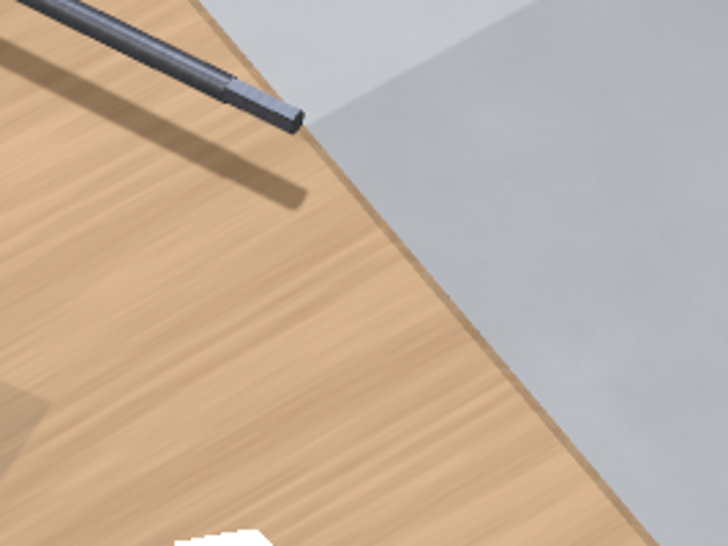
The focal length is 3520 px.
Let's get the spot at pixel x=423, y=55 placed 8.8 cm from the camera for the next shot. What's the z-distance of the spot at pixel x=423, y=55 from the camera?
144.9 cm.

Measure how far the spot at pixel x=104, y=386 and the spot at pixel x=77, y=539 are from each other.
2.2 cm.

